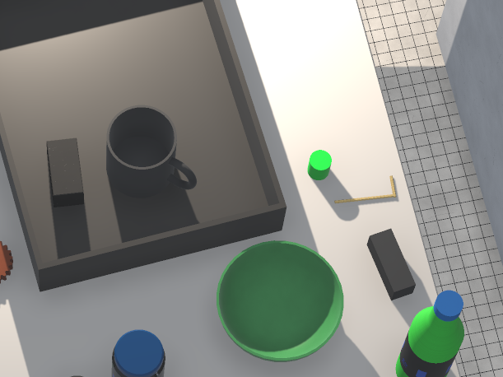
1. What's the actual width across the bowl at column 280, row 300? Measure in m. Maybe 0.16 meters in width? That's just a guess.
0.15
